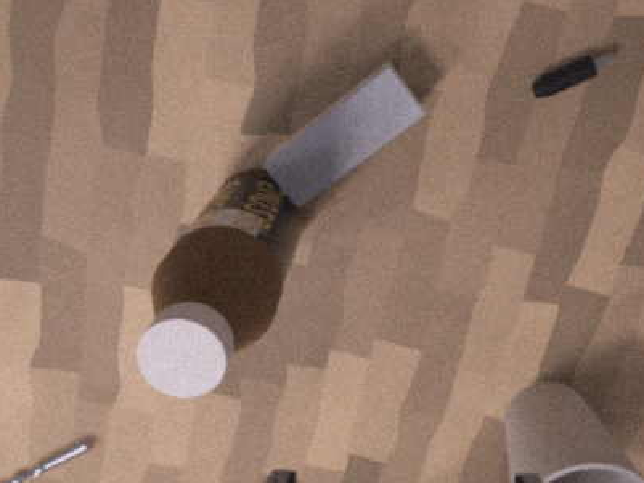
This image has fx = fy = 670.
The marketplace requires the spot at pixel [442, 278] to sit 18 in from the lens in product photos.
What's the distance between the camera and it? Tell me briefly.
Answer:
Around 15.1 in.
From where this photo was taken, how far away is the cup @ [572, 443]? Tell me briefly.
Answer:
Roughly 13.2 in from the viewpoint.
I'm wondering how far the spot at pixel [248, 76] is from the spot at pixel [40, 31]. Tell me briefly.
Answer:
Around 4.2 in.
